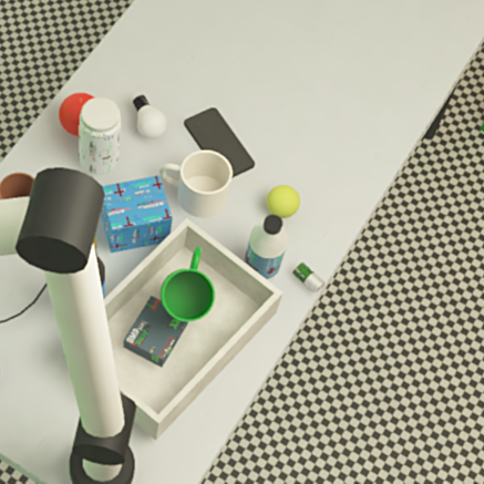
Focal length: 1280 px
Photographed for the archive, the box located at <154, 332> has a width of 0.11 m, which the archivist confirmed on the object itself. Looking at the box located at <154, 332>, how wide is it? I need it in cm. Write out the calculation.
Actual span = 11.0 cm (given)
No estimate is needed, so the answer is 11.0 cm.
